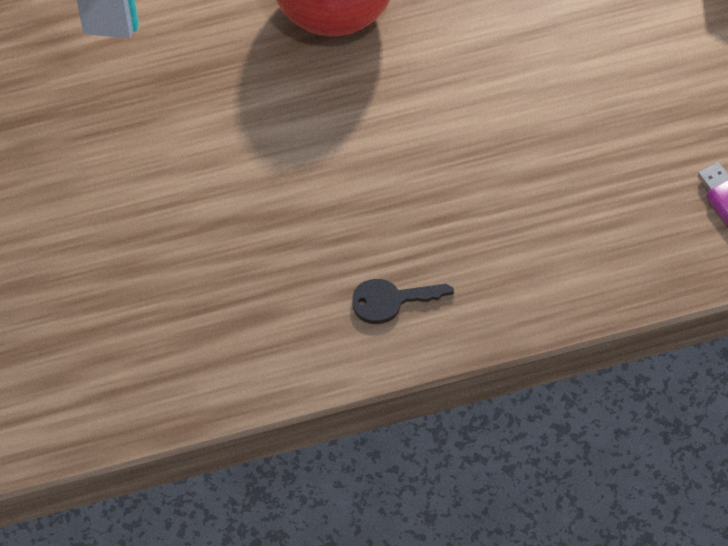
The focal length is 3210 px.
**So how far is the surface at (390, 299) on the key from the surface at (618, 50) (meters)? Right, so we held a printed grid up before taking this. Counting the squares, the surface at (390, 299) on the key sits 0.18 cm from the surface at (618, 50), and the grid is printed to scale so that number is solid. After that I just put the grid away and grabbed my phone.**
It looks closer to 0.18 m, so I'd double-check that 0.18 cm.

